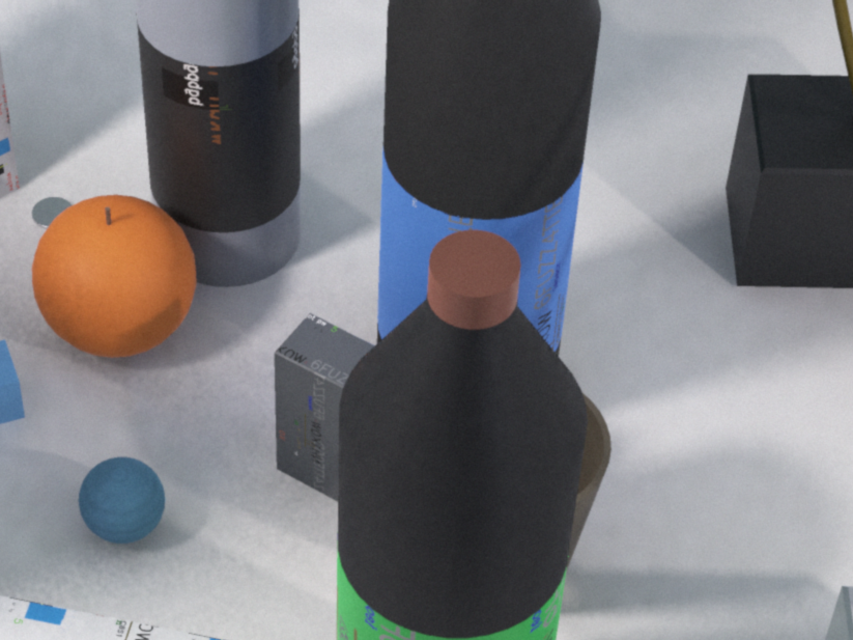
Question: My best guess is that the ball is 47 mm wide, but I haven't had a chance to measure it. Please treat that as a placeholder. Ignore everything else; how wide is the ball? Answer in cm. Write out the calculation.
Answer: Depth ≈ 104.6 cm
Opposite edges: (79, 500), (164, 500)
Span in pixels = 164 − 79 = 85 px
Focal length ≈ 2300 px
True span = depth × span in pixels / focal length = 104.6 × 85 / 2300 = 3.9 cm
